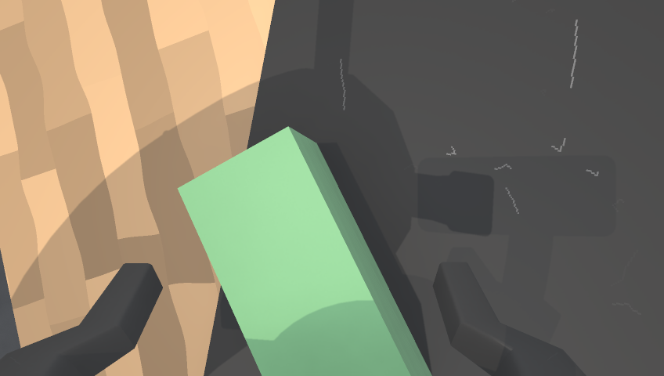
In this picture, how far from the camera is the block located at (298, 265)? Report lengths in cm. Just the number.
11.3
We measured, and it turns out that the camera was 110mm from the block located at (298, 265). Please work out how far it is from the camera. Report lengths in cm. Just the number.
11
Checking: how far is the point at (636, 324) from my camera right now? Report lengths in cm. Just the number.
12.9
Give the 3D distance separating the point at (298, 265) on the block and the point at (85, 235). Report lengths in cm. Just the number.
13.6
